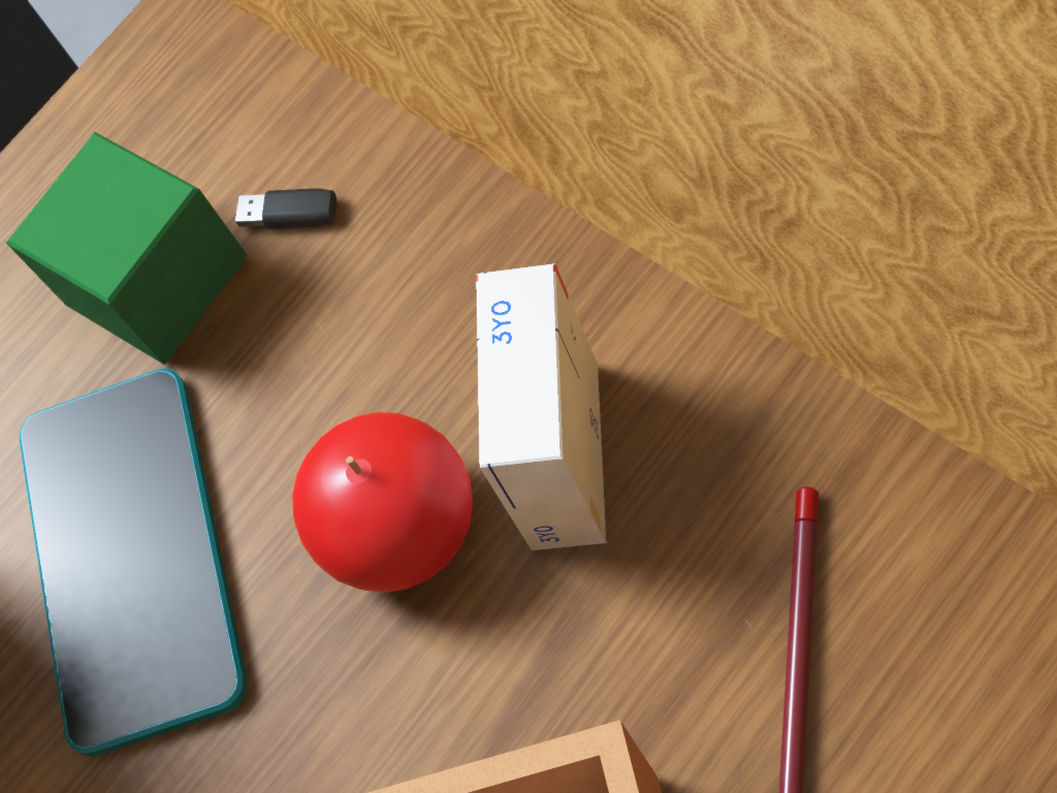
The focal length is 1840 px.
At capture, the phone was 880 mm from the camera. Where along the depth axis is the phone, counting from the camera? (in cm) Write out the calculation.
Distance ~ 88.0 cm (as stated)
There's nothing to calculate: the depth is 88.0 cm.
